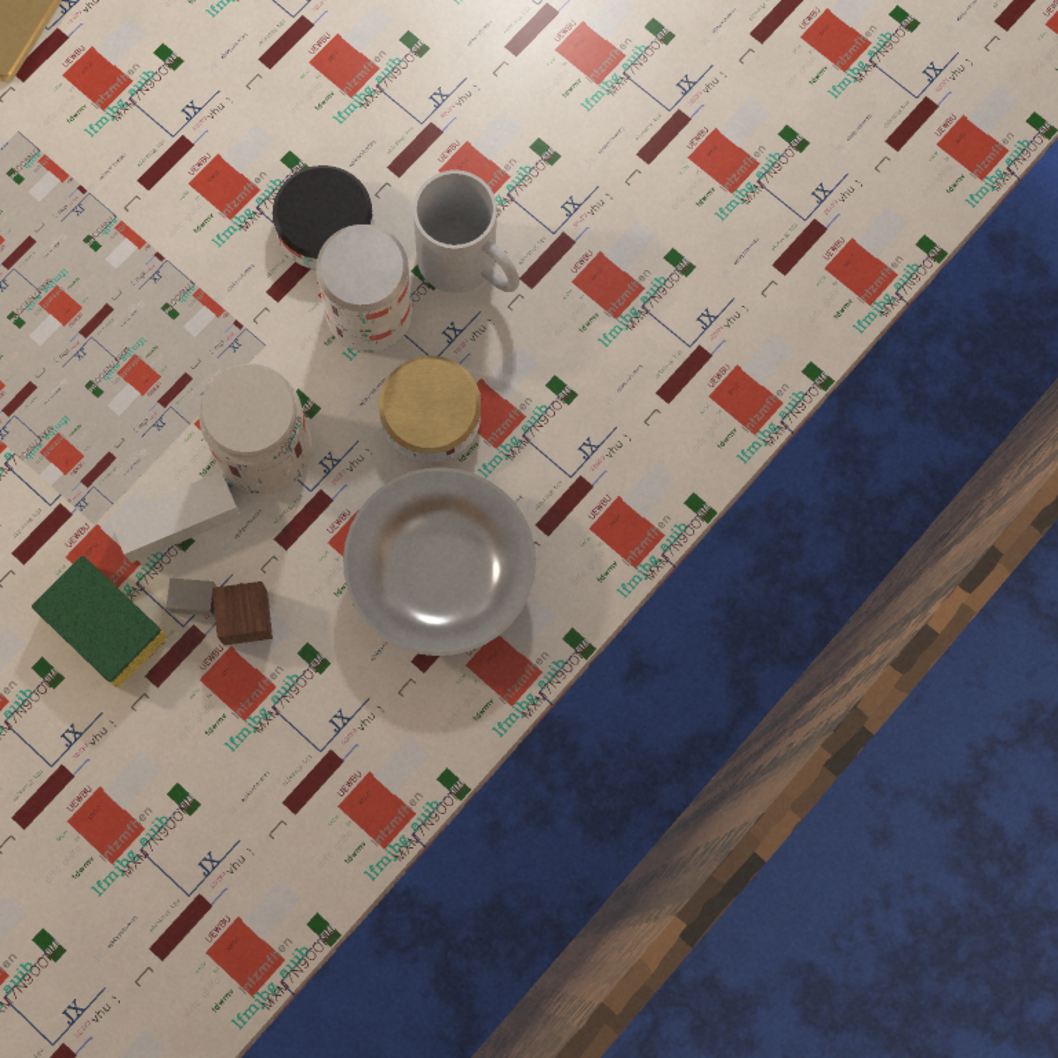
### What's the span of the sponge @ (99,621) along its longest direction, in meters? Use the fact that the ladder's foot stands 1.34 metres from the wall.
0.1 metres

